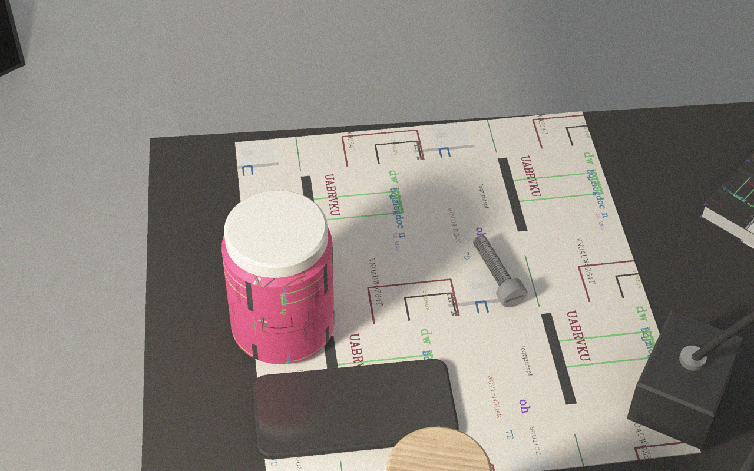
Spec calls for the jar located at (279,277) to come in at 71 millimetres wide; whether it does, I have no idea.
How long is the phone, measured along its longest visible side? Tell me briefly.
It's about 148 millimetres long.
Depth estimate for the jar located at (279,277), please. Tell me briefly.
917 millimetres.
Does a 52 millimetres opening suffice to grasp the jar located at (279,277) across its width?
no
